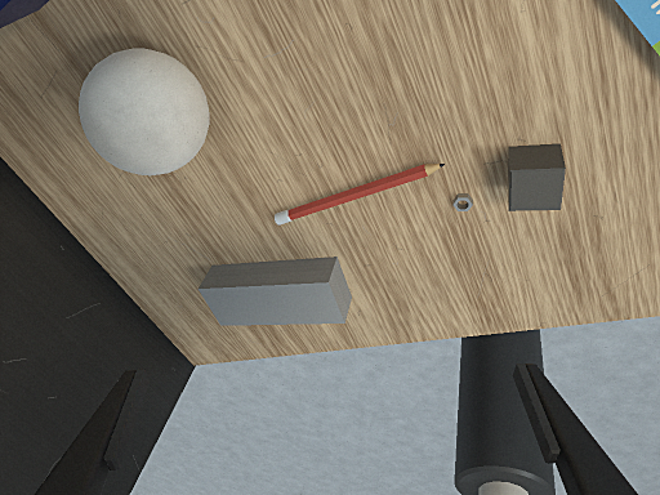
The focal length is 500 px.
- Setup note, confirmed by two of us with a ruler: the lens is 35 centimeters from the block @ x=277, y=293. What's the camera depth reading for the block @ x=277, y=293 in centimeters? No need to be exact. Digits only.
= 35
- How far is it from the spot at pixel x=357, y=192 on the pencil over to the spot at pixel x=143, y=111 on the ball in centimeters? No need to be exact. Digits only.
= 13
